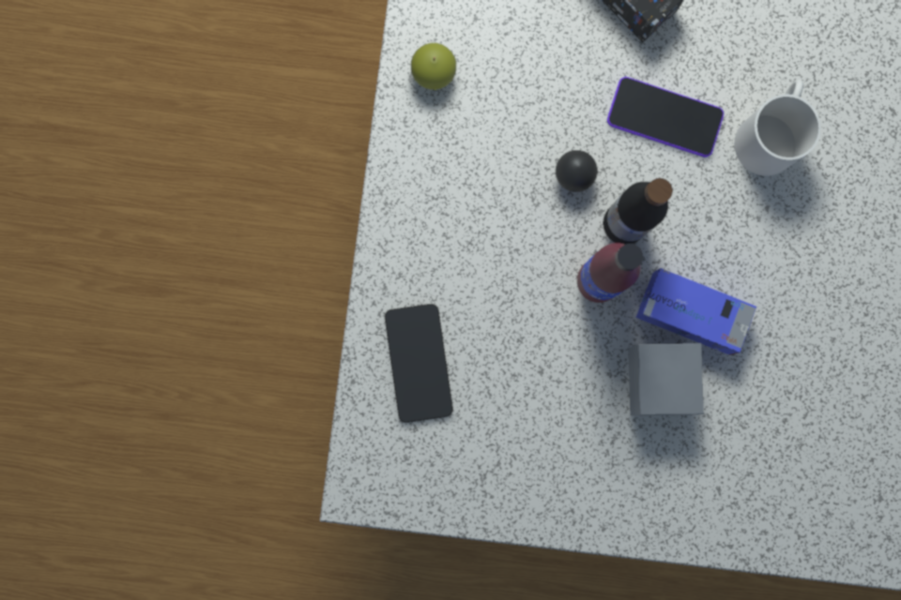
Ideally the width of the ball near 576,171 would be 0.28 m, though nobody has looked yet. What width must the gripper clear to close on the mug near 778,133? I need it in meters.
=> 0.12 m
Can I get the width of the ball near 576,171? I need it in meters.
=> 0.05 m
